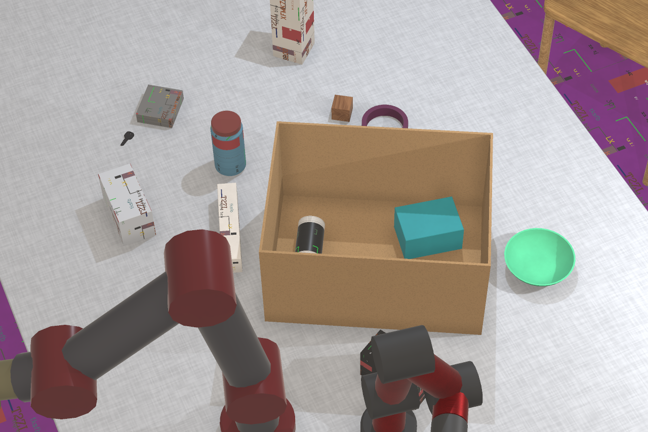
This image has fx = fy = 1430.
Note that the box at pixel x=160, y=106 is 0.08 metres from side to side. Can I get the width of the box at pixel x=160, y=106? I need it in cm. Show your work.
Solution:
Actual size = 8.0 cm (from the question)
No estimate is needed, so the answer is 8.0 cm.
